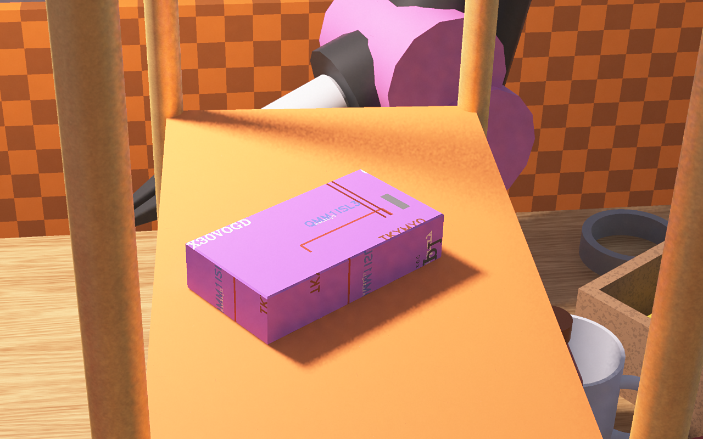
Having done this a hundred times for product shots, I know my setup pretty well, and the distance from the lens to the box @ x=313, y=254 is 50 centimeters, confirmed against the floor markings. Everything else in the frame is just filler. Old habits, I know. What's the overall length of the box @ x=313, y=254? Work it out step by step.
Depth ≈ 50.0 cm (from the question)
Edge pixels: (208, 301), (430, 207)
Span in the image = √((430 - 208)² + (301 - 207)²) = 241 px
Focal length ≈ 1270 px
Physical span = depth × span in the image / focal length = 50.0 × 241 / 1270 = 9.5 cm
